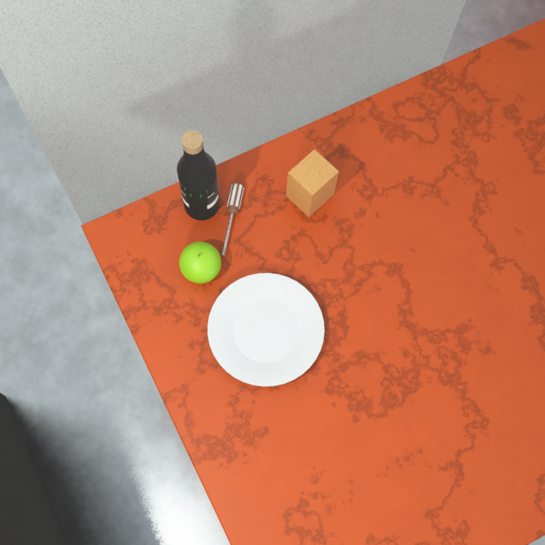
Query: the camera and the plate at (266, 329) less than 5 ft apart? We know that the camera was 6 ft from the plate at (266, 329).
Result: Nope
